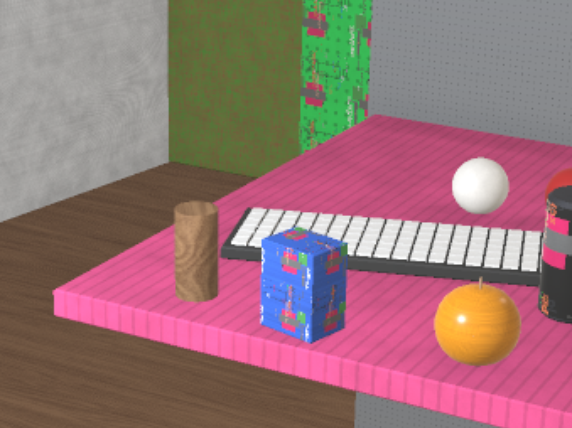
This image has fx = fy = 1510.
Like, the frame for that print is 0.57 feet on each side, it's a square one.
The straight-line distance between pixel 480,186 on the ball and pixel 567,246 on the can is 1 foot.
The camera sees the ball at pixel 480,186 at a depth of 5.6 feet.
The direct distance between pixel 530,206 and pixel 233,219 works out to 1.2 feet.
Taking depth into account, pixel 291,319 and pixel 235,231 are 0.8 feet apart.
